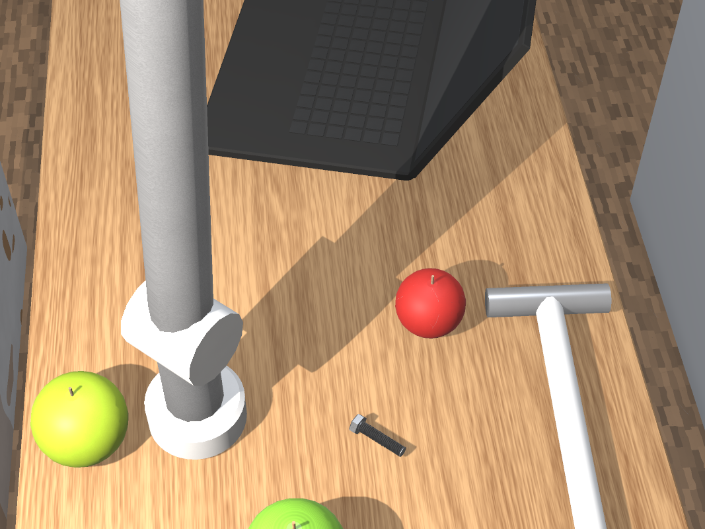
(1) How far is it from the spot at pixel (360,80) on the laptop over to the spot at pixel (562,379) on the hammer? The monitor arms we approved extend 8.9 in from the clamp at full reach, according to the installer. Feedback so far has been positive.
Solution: around 16.5 in
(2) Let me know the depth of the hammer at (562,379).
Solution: around 42.1 in
